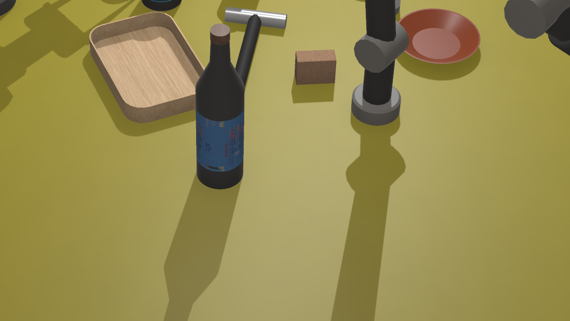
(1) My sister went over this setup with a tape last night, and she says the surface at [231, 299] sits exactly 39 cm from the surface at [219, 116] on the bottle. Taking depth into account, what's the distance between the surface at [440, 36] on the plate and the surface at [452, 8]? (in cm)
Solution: 12
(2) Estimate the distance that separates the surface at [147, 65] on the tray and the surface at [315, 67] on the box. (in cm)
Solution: 41
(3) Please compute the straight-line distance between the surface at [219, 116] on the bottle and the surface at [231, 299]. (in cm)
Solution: 39
